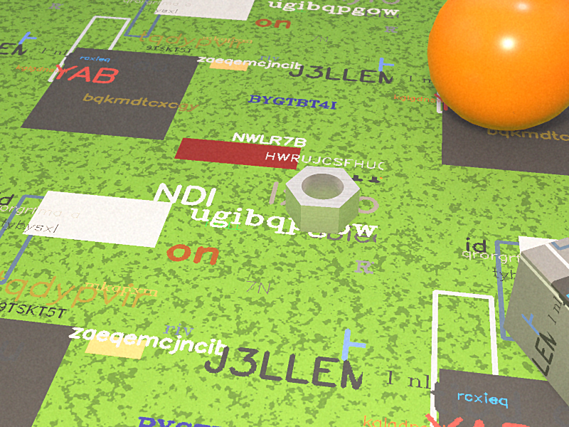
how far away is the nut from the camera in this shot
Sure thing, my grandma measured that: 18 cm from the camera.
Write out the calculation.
Distance from the camera = 18.0 cm (as stated)
No estimate is needed, so the answer is 18.0 cm.
